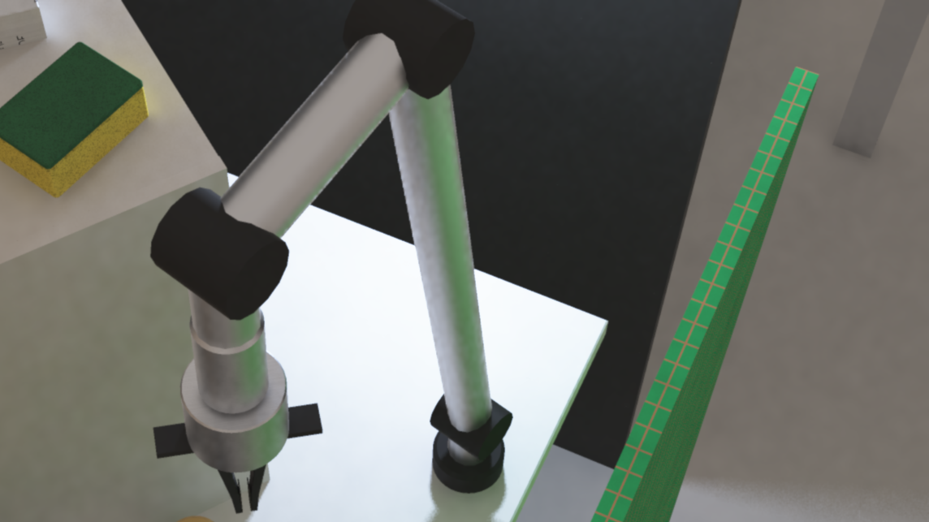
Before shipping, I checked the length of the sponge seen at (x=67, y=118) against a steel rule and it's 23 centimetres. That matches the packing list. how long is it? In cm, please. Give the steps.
Real span = 23.0 cm (from the question)
Answer: 23.0 cm
